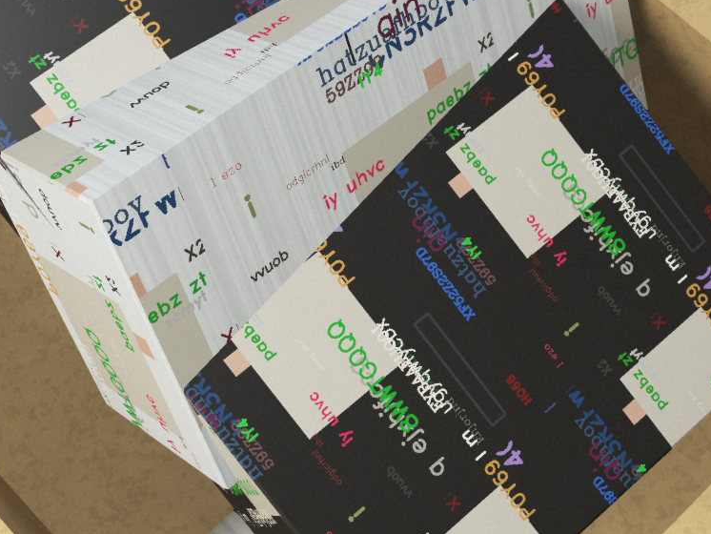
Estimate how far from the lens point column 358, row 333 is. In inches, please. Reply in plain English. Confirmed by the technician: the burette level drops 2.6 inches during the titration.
14.7 inches.
